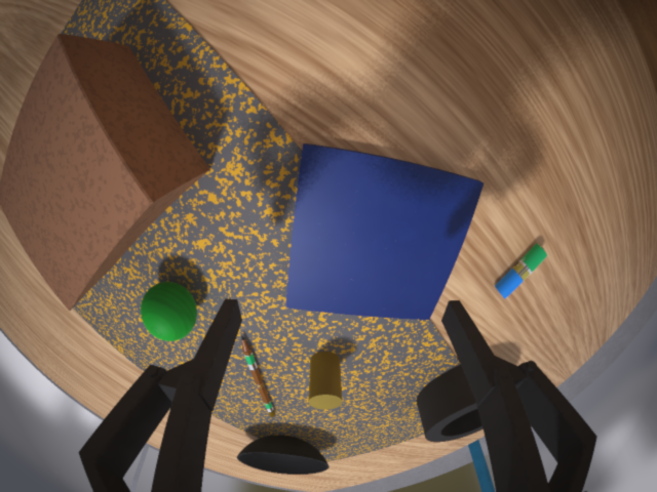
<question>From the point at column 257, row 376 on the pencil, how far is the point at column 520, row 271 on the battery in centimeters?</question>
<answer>About 24.1 cm, straight-line.</answer>
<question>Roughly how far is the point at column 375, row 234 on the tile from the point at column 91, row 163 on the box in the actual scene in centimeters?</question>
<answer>Just about 14.8 cm.</answer>
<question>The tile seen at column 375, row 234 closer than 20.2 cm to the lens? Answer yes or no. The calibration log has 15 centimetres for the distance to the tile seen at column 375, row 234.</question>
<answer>yes</answer>
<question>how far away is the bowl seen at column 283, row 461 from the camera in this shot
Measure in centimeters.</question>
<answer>32.3 cm.</answer>
